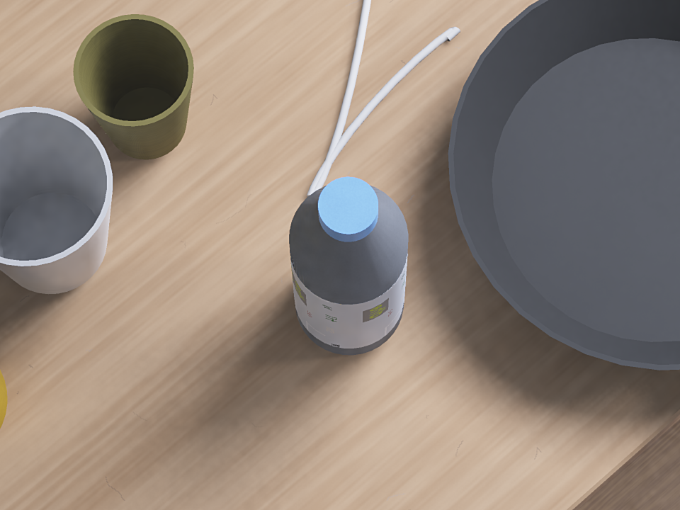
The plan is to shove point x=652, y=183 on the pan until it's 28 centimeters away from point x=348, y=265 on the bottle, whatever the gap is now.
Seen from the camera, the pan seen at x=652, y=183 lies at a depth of 129.7 centimeters.
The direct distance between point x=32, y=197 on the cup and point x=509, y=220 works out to 27.5 centimeters.
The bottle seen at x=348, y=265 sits 114 centimeters from the camera.
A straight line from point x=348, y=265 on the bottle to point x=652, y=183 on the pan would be 24 centimeters long.
